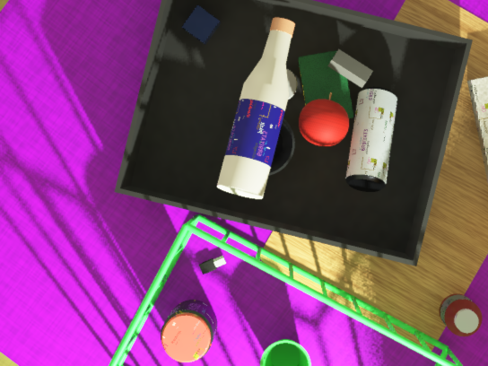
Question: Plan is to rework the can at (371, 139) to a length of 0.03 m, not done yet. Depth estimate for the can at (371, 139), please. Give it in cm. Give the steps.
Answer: Physical size ≈ 14.0 cm
Edge pixels: (364, 191), (379, 87)
Size in the image = √((379 − 364)² + (191 − 87)²) = 105 px
Focal length ≈ 1350 px
Distance from the camera = focal length × physical size ÷ size in the image = 1350 × 14.0 ÷ 105 = 180.0 cm
